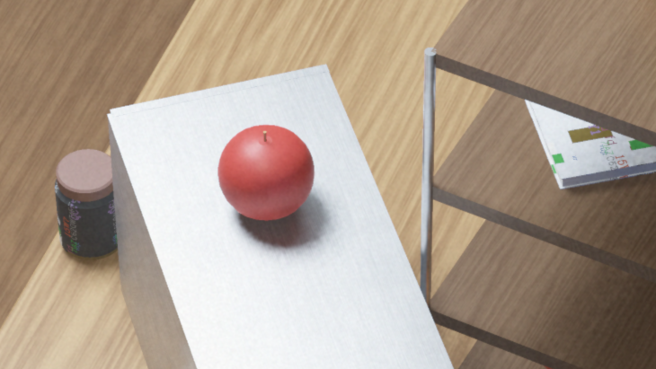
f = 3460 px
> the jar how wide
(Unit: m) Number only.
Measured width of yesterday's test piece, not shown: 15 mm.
0.05
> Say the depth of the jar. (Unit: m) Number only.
3.12
